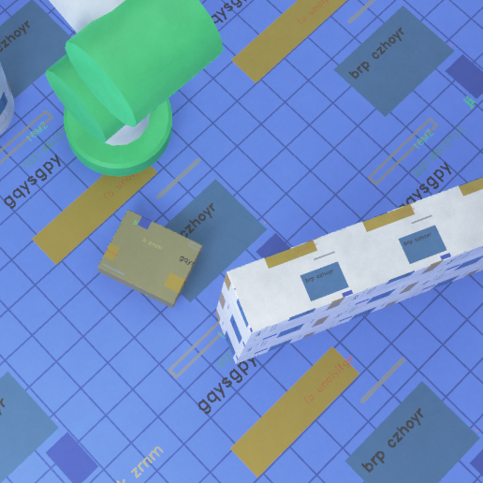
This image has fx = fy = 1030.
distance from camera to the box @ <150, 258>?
1.069 m.
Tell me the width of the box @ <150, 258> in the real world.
It's about 0.088 m across.
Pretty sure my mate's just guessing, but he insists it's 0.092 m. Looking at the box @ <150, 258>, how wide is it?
About 0.088 m.
